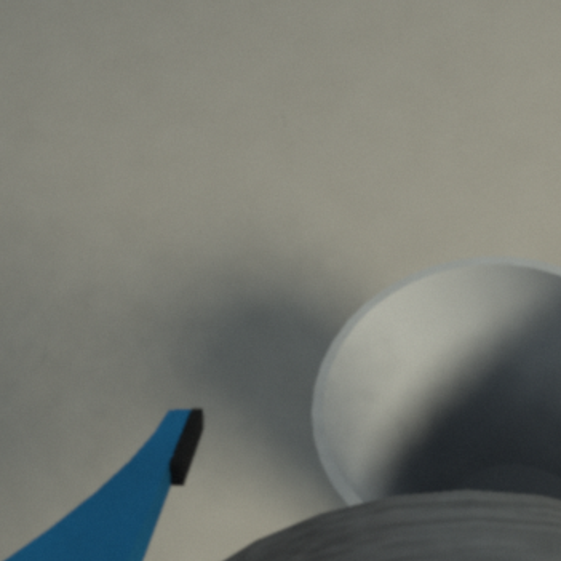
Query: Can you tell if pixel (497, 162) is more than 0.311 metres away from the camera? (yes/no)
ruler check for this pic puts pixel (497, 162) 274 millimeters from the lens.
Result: no
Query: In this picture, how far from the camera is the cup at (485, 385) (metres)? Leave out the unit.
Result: 0.176
